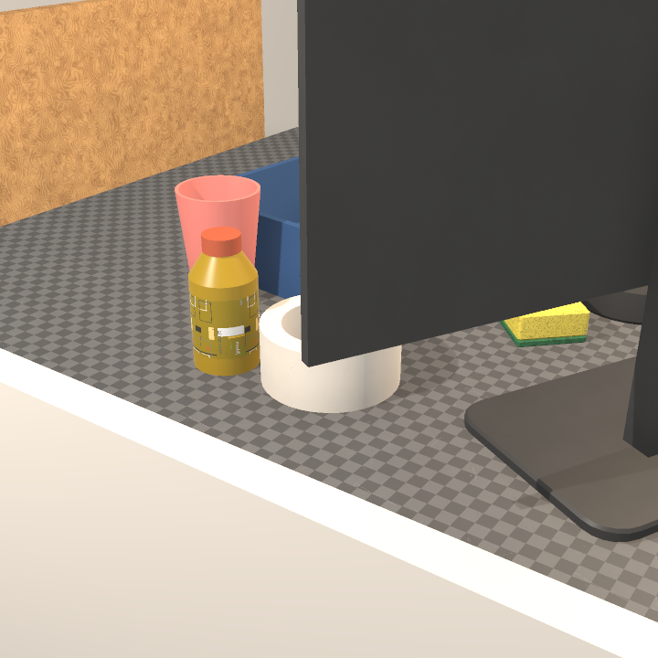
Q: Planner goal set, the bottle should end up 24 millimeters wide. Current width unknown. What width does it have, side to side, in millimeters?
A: 51 millimeters
